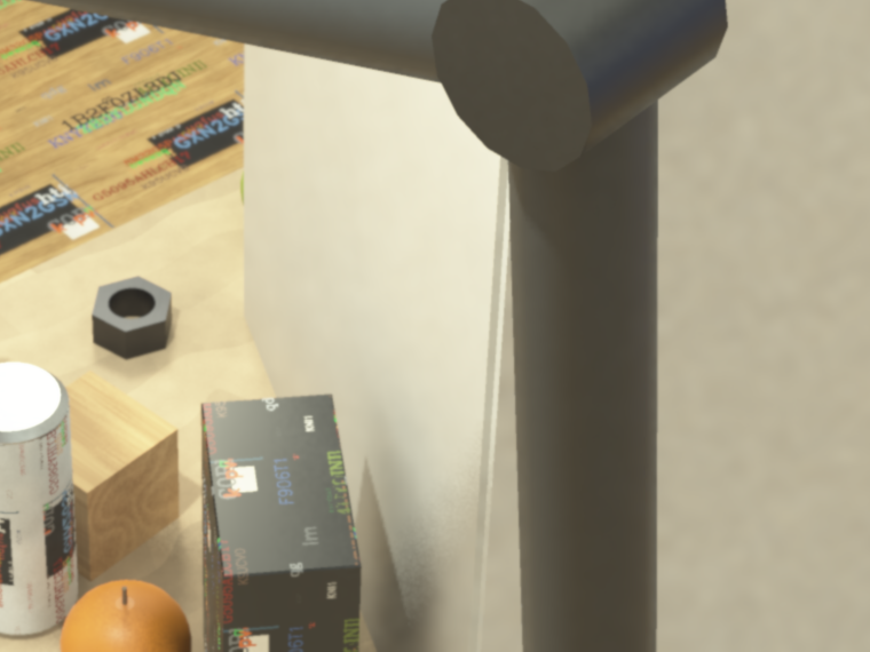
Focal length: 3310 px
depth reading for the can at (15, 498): 1.51m
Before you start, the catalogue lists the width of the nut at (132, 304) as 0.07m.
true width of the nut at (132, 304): 0.07m
